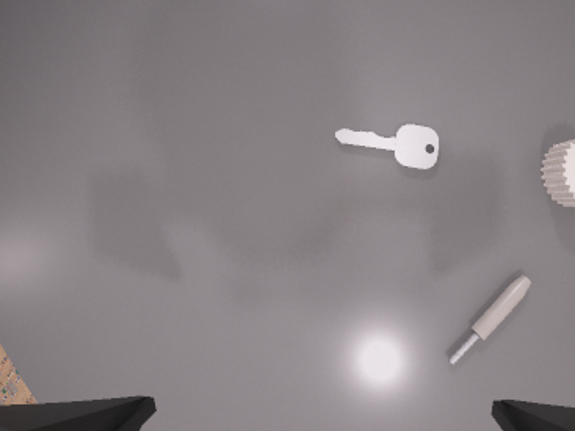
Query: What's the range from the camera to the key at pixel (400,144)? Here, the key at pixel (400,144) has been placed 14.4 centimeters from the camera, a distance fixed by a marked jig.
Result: 14.4 centimeters.
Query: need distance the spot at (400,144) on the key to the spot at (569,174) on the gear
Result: Approximately 7.3 centimeters.
